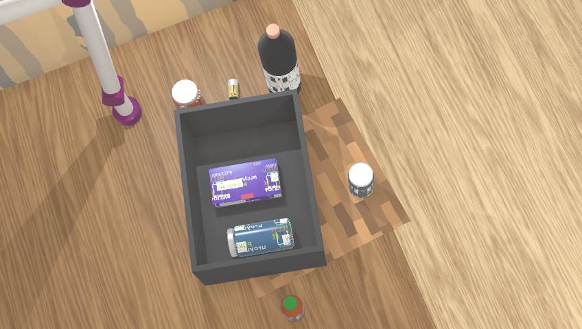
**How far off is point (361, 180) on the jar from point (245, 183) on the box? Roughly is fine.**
0.3m

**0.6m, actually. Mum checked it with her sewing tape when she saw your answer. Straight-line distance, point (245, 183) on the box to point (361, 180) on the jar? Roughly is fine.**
0.6m

